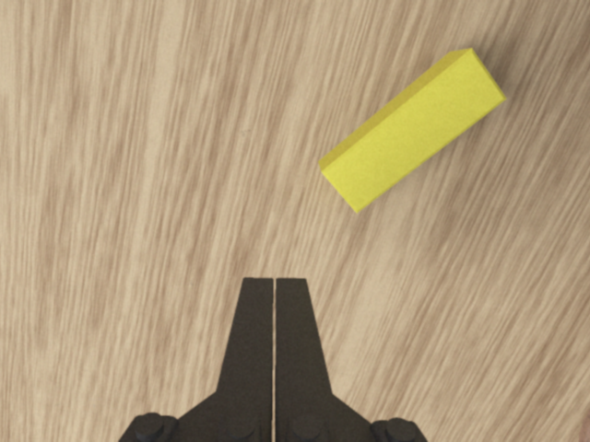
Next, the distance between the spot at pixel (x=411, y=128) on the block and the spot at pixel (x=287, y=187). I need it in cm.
5.8 cm

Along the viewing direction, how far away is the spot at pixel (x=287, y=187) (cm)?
18.3 cm

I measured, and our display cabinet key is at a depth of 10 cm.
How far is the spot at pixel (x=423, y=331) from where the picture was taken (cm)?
20.9 cm

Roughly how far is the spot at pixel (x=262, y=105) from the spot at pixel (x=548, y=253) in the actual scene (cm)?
14.6 cm

